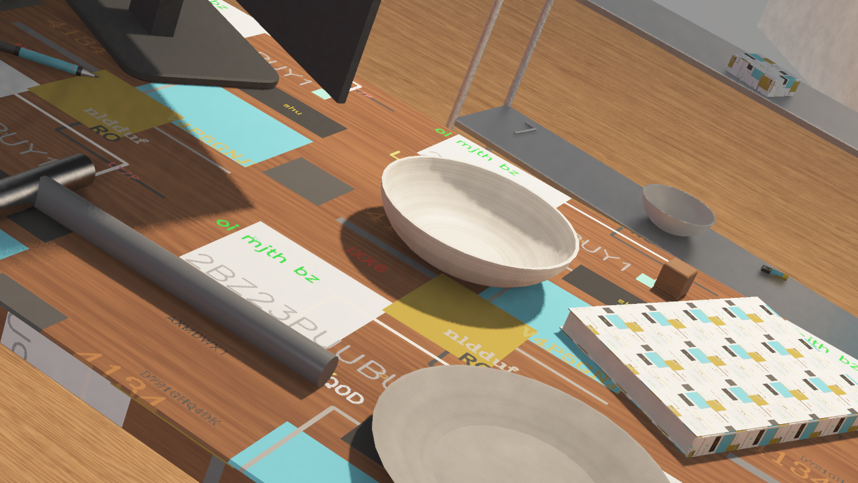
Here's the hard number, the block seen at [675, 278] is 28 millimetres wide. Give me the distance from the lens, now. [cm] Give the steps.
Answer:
Real size = 2.8 cm, as given
Edges: (661, 269), (689, 286)
Apparent size = √((689 − 661)² + (286 − 269)²) = 33 px
Focal length ≈ 1440 px
Distance = focal length × real size / apparent size = 1440 × 2.8 / 33 = 122.2 cm
